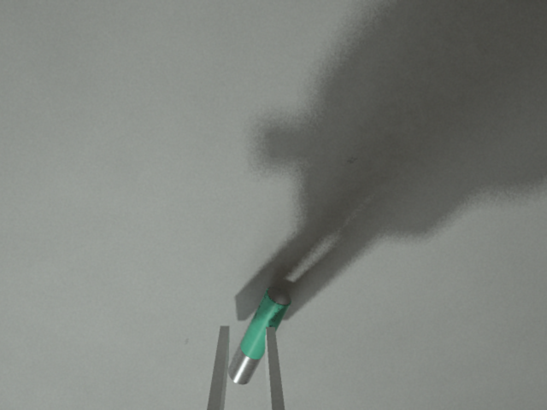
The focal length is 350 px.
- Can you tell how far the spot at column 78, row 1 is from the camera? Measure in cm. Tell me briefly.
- Roughly 9.2 cm.
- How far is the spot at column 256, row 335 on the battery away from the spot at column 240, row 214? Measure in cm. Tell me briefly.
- About 4.8 cm apart.
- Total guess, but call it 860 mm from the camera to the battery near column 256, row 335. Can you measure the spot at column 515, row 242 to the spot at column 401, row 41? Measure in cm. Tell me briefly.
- approx 8.8 cm
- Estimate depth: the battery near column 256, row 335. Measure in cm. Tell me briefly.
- It's roughly 13.4 cm from the lens.
